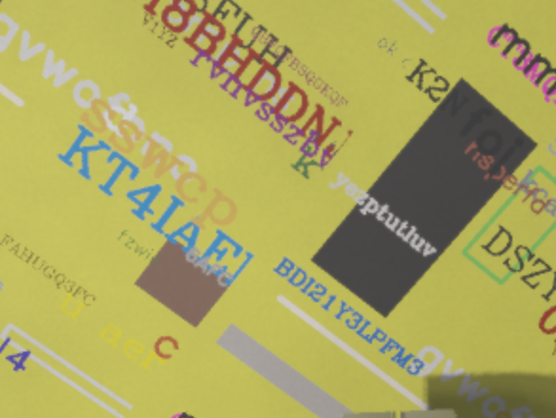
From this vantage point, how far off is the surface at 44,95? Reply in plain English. 13.3 cm from the camera.
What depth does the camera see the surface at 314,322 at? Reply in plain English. Depth: 13.4 cm.
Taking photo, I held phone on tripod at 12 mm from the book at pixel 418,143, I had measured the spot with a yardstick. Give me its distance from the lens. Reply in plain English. It looks closer to 12.3 cm, so I'd double-check that 12 mm.
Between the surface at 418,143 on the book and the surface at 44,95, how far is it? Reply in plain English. roughly 6.8 cm
